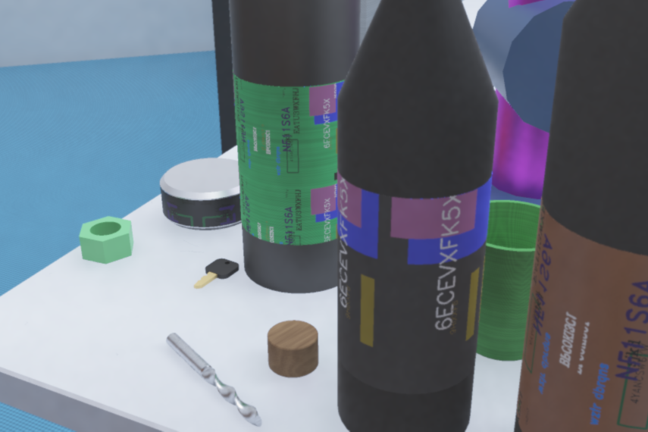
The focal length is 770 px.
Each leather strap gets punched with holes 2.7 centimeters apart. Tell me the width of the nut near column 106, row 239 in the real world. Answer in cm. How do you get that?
Depth ≈ 60.7 cm
Opposite edges: (80, 244), (132, 236)
Span in pixels = √((132 - 80)² + (244 - 236)²) = 53 px
Real span = depth × span in pixels / focal length = 60.7 × 53 / 770 = 4.2 cm
